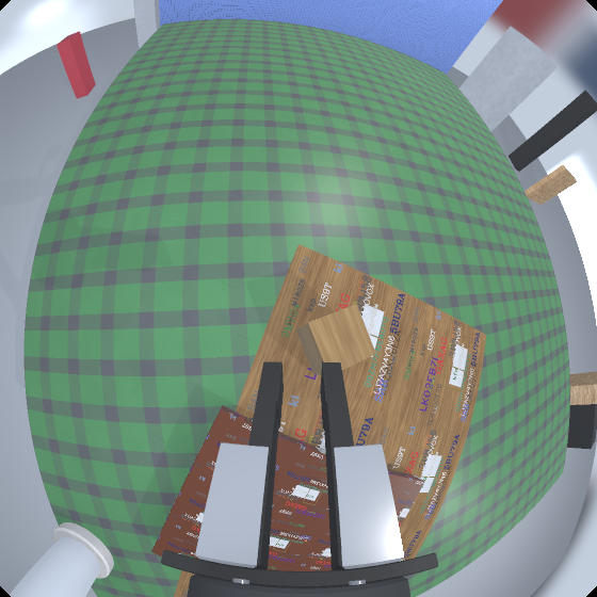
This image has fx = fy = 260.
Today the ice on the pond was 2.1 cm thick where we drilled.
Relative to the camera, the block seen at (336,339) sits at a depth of 22.5 cm.
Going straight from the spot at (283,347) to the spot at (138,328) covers 15.6 cm.
